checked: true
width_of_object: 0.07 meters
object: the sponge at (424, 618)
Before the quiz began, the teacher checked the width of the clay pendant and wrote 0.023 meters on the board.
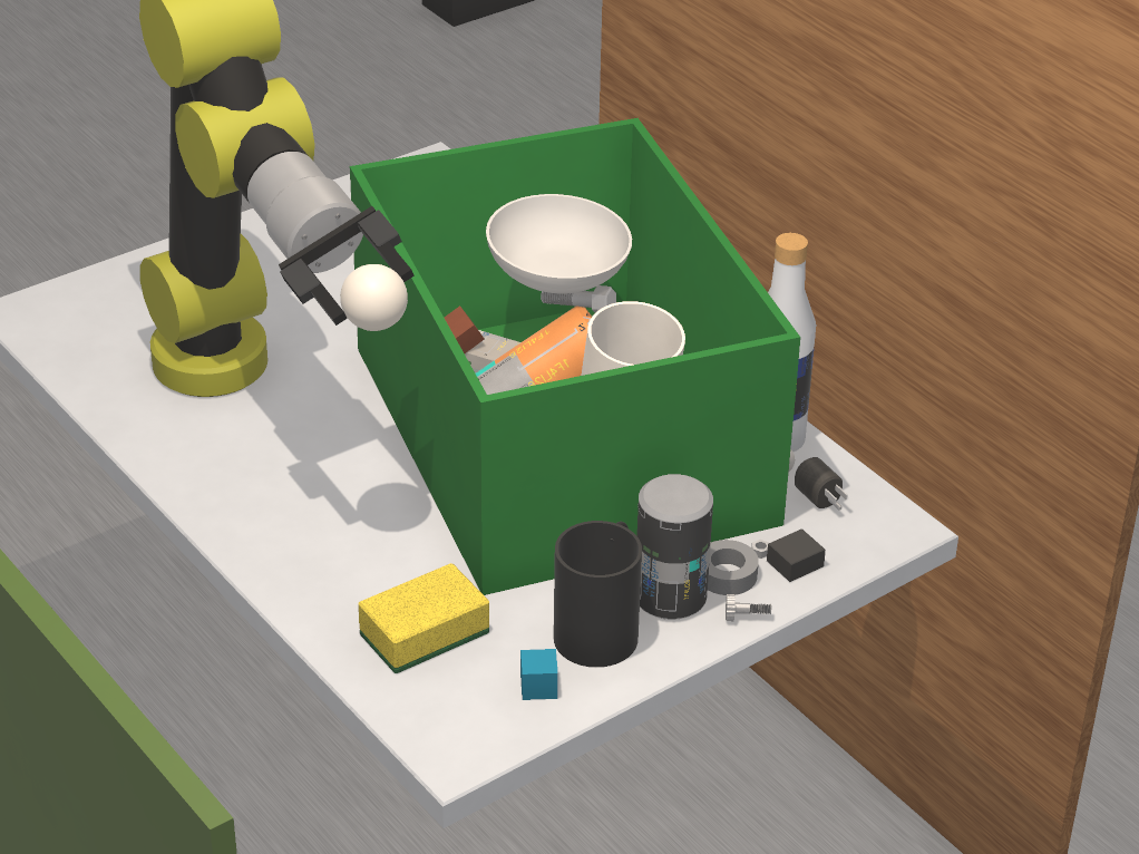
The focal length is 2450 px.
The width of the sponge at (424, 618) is 0.07 meters.
